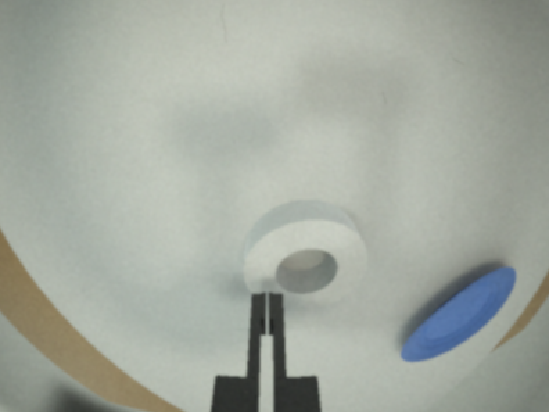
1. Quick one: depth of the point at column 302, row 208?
roughly 113mm
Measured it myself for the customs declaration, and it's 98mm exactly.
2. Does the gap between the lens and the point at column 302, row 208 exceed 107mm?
no
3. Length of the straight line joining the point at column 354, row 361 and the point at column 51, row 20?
roughly 319mm
